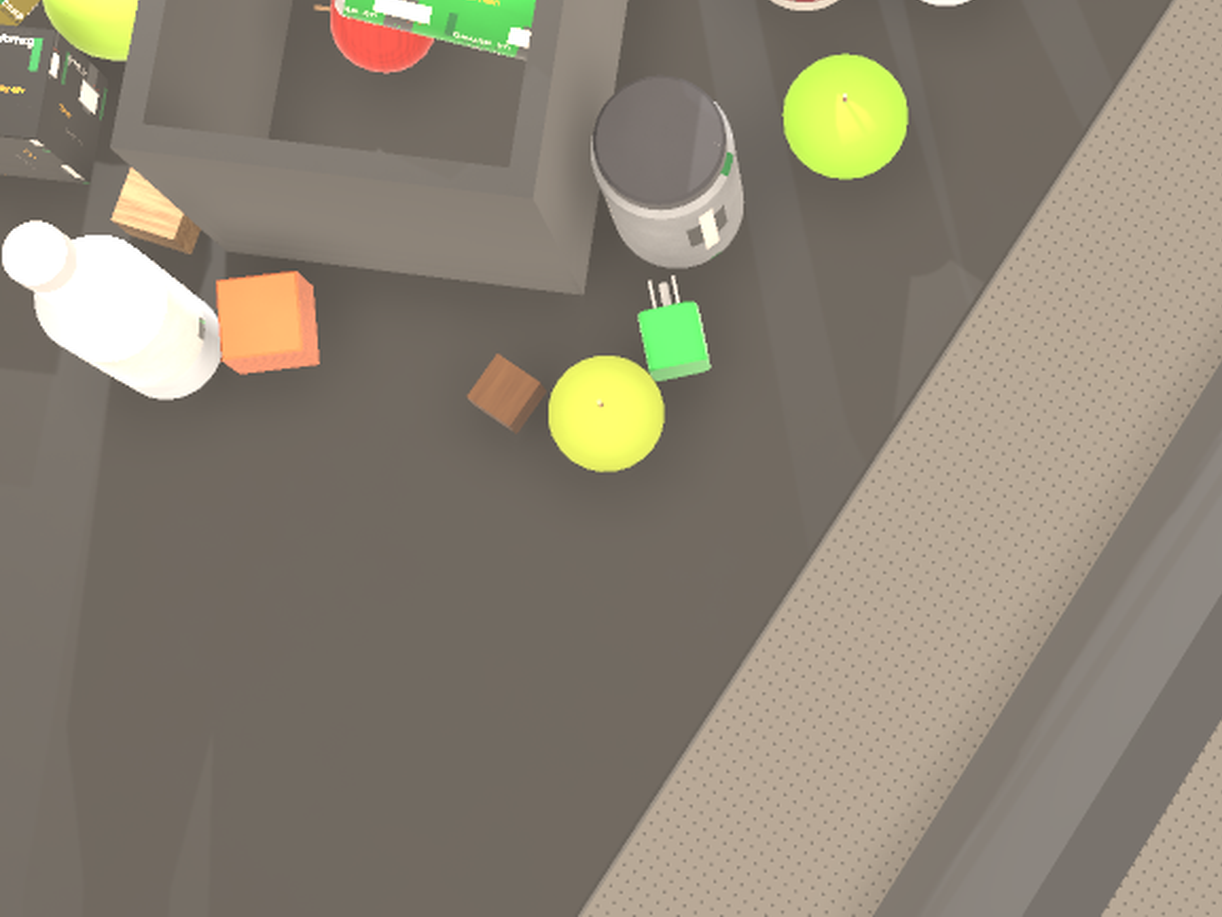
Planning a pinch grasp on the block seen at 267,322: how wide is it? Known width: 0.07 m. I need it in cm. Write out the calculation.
True span ≈ 7.0 cm (from the question)
So the width is 7.0 cm.
